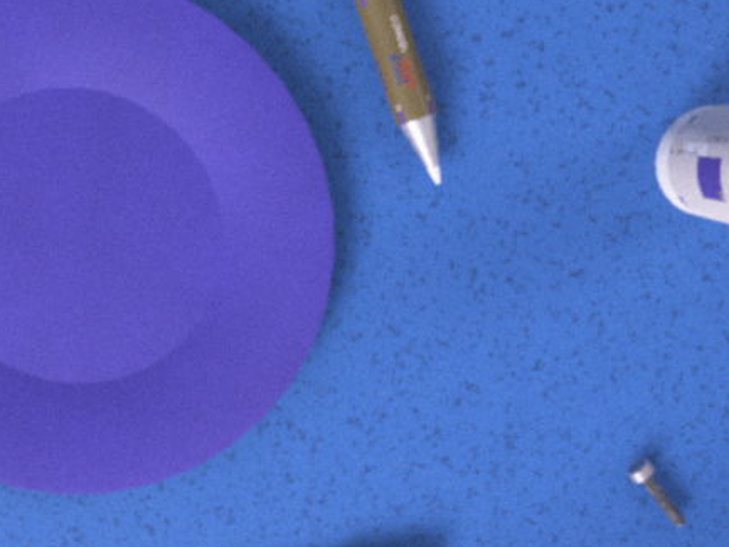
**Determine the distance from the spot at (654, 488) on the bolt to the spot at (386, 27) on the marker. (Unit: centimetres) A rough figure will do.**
Approximately 24 cm.

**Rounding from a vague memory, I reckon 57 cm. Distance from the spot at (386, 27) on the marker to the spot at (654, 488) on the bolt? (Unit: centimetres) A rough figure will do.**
Approximately 24 cm.

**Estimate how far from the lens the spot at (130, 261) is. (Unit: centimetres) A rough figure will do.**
Approximately 43 cm.

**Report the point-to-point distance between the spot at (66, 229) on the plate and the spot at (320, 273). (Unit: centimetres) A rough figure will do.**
Approximately 11 cm.

